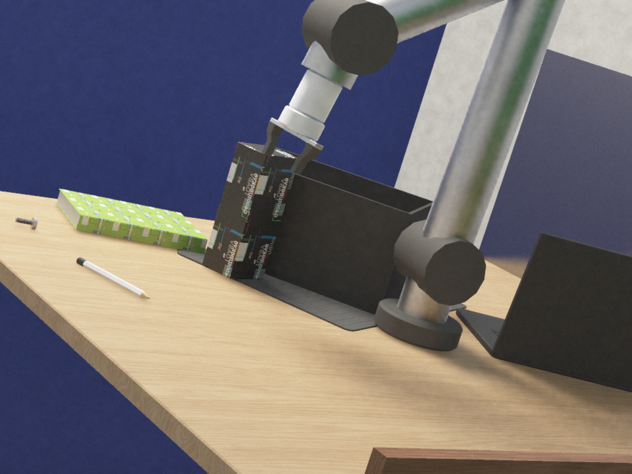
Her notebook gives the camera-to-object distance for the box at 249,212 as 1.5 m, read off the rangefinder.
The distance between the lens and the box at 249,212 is 1.5 m.
